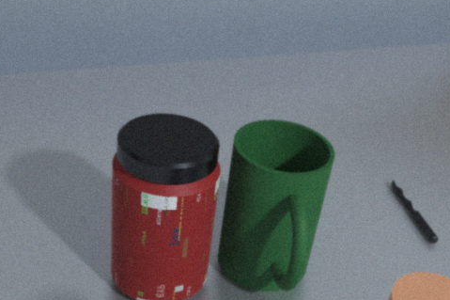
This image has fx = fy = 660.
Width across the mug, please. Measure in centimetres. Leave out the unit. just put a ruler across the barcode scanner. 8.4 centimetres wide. 6.4
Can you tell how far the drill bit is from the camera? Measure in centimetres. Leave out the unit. 57.1
